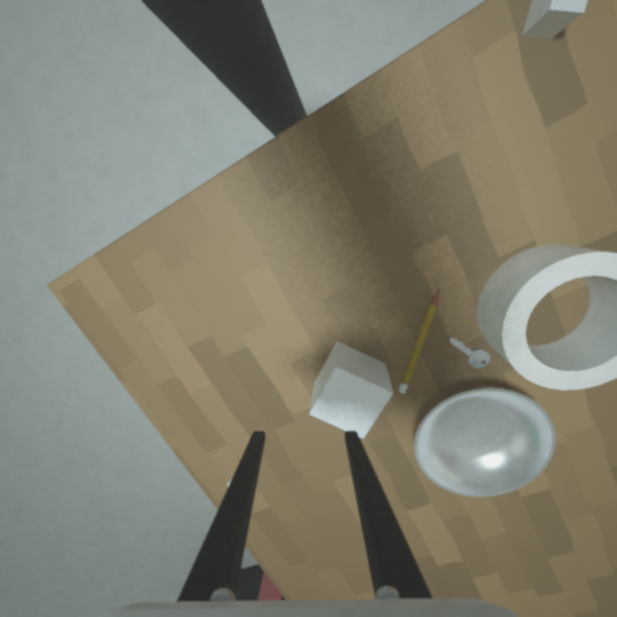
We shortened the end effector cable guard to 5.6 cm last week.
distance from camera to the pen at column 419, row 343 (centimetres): 29.1
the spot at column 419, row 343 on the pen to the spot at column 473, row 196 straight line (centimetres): 13.3
